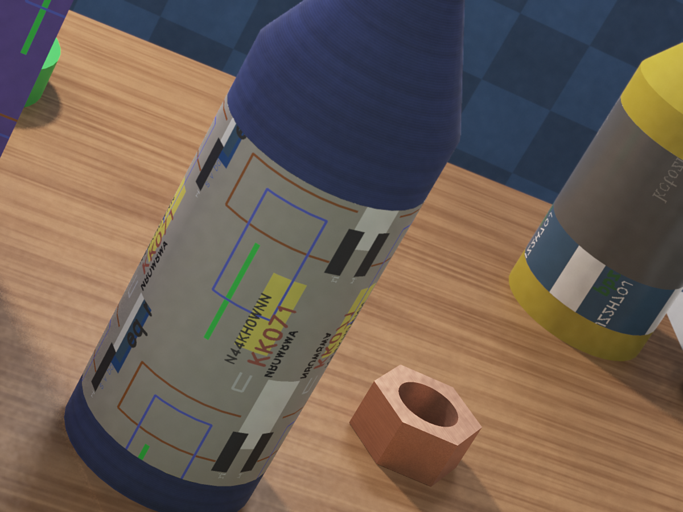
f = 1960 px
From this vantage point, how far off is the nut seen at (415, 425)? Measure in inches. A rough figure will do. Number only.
27

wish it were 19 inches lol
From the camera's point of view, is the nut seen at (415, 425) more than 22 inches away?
yes

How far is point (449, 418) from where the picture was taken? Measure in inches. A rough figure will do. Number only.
28

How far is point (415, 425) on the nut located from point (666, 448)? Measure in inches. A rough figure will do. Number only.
7

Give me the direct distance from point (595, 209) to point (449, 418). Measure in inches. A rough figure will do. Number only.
6

